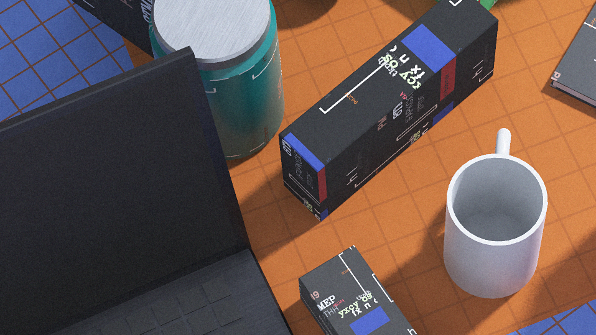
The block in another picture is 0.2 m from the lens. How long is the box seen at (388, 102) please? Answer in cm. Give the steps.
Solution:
Depth: about 141.7 cm
Edge pixels: (287, 188), (491, 14)
Apparent size = sqrt((491 - 287)^2 + (188 - 14)^2) = 268 px
Focal length: about 1980 px
Physical size = depth * apparent size / focal length = 141.7 * 268 / 1980 = 19.2 cm
